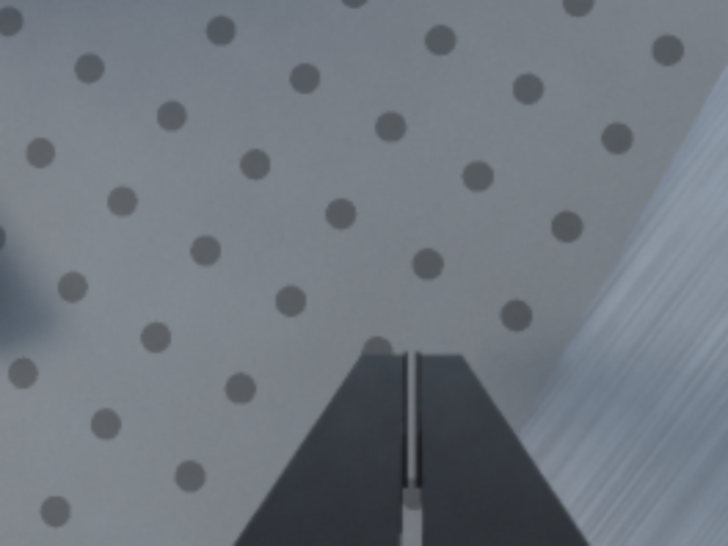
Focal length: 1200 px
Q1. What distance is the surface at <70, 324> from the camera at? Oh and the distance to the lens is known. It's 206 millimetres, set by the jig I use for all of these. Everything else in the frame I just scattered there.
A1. Using the given value, 206 millimetres.

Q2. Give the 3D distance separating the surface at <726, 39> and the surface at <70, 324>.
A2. 119 millimetres

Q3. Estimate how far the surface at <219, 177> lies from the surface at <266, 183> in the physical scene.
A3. 8 millimetres

